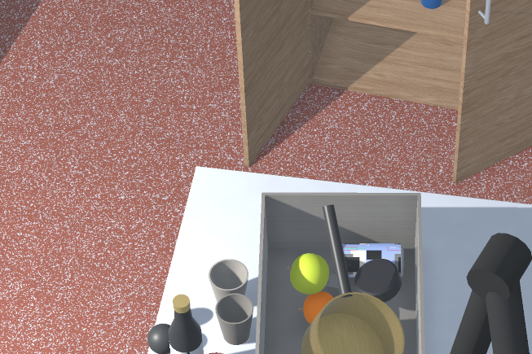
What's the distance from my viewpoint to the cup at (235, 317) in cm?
346 cm
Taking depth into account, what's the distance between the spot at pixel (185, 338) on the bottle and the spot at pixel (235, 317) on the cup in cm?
21 cm
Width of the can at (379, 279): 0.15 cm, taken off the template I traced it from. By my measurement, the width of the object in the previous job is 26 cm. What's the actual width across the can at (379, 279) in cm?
I think there's been a mix-up: it looks like 9 cm, not 0.15 cm.
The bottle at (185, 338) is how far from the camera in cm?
327 cm
